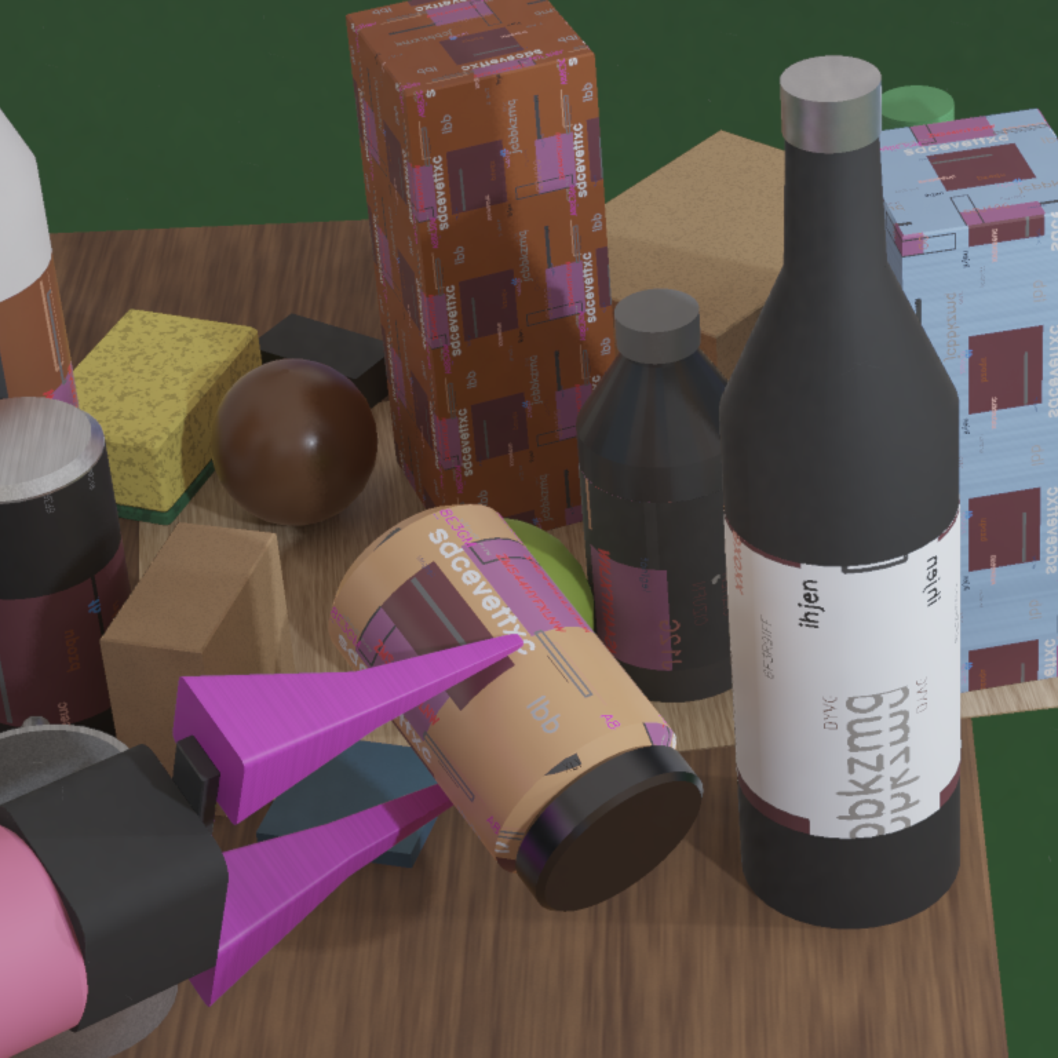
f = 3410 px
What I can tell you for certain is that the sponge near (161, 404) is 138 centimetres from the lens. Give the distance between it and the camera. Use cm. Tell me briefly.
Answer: 138 centimetres from the camera.
